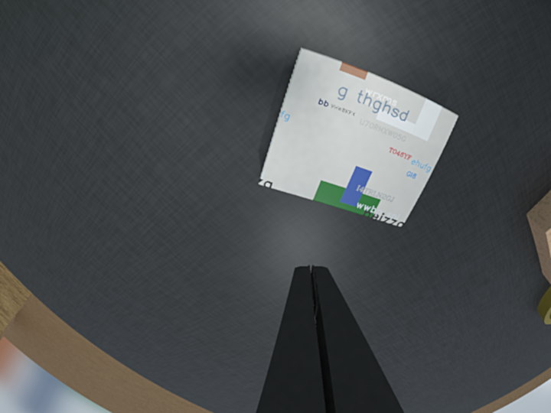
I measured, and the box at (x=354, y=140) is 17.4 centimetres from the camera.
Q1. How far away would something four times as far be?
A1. 69.6 centimetres.

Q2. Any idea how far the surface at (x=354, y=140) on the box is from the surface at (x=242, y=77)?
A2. Roughly 8.5 centimetres.

